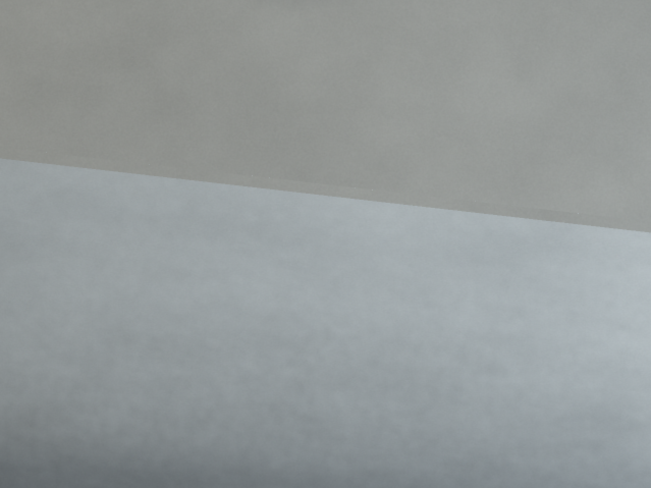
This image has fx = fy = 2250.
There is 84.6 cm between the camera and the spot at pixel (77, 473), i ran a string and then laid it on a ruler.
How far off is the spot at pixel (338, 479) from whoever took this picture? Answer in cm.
approx. 80.8 cm

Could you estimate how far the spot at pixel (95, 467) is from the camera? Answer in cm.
approx. 83.6 cm

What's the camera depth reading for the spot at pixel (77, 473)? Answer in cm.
84.6 cm

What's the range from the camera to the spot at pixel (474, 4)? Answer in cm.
approx. 60.2 cm

